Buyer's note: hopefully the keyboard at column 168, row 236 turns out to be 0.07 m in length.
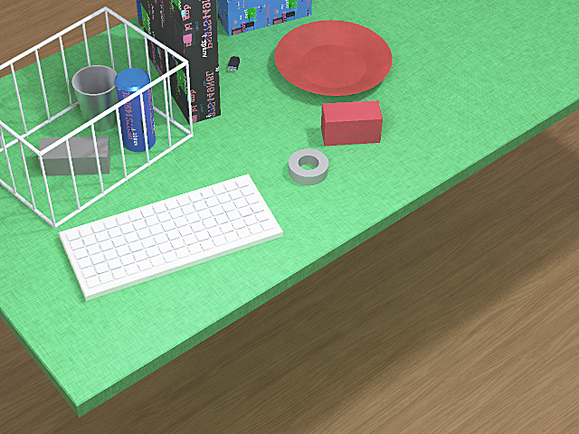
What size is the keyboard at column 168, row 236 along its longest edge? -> roughly 0.3 m
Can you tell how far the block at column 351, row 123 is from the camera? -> roughly 1.75 m
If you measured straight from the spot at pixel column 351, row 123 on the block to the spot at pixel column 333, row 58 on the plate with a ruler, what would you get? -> roughly 0.22 m
